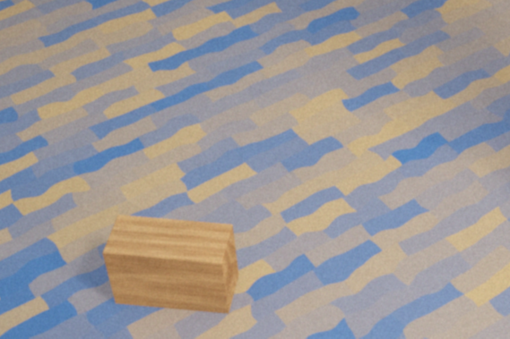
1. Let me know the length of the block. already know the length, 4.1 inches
4.1 inches
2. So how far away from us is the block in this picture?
29.9 inches
